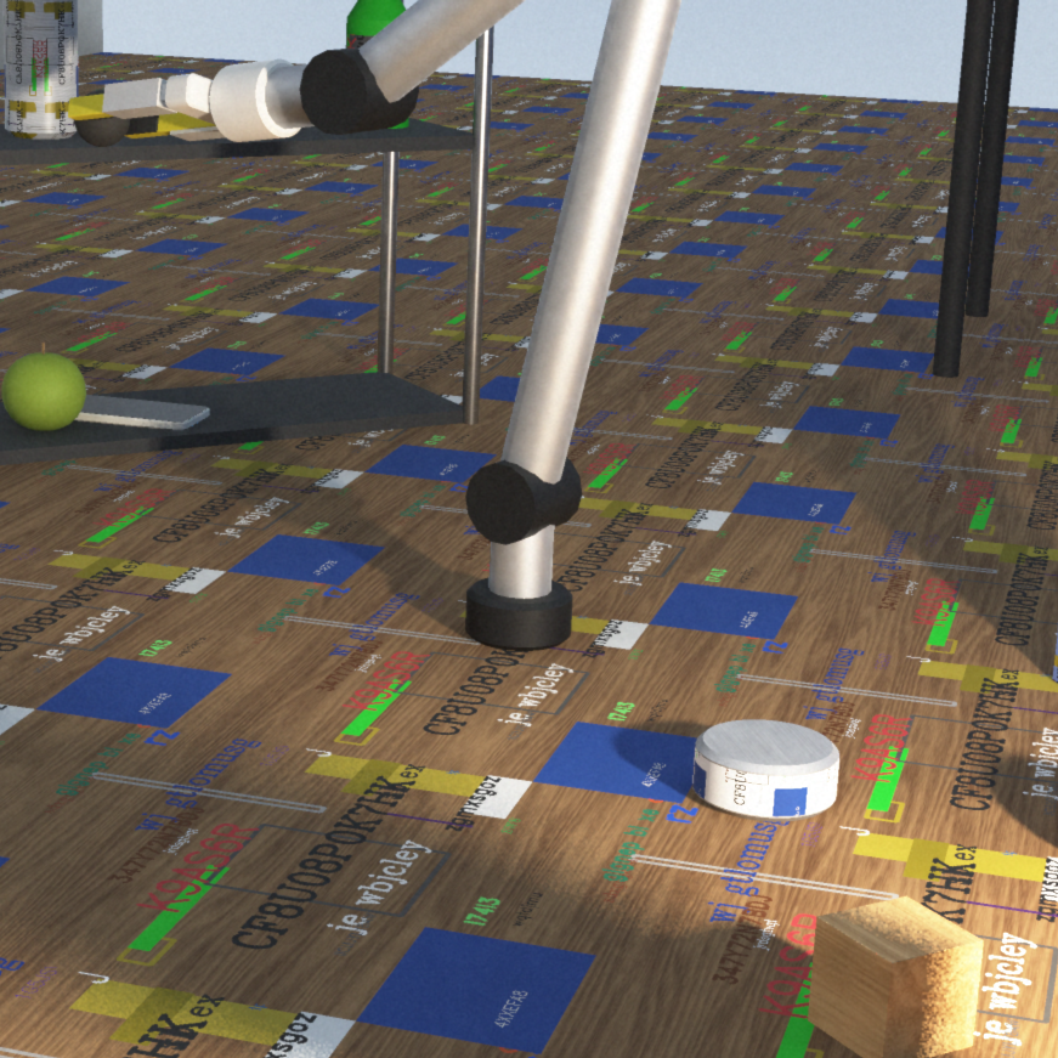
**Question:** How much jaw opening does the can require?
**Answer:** 8.4 cm

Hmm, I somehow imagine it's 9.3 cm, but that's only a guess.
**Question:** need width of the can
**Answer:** 8.4 cm

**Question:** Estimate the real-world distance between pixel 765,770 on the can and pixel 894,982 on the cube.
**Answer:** 29.6 cm

